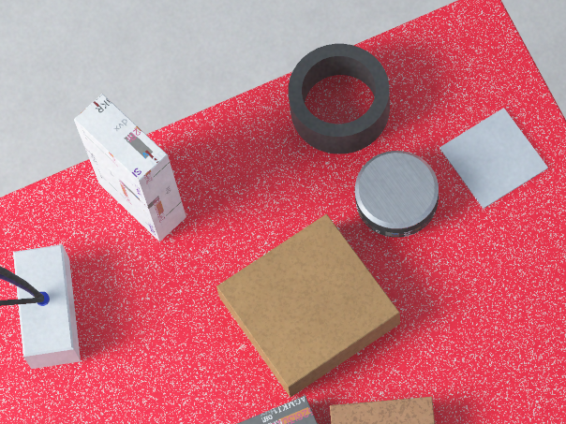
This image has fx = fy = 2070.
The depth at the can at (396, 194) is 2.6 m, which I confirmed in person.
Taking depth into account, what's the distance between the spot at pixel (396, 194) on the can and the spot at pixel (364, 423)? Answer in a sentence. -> The vector from the spot at pixel (396, 194) on the can to the spot at pixel (364, 423) has a length of 0.3 m.
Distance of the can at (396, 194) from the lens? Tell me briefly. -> The can at (396, 194) sits 2.6 m from the camera.
